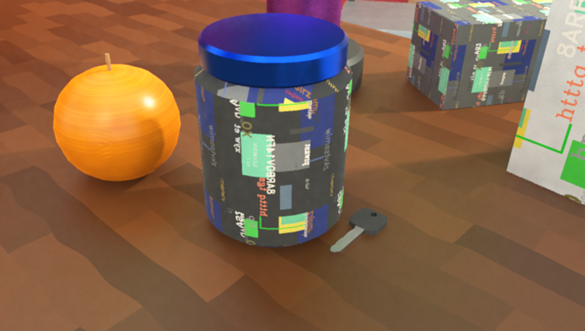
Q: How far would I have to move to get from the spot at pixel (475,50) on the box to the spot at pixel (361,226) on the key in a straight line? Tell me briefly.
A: I get 0.203 m.
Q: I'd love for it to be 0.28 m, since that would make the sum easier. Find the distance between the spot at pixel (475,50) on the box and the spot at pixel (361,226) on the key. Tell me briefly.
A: approx 0.203 m
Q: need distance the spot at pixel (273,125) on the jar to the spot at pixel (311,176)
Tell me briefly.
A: It's about 0.036 m.
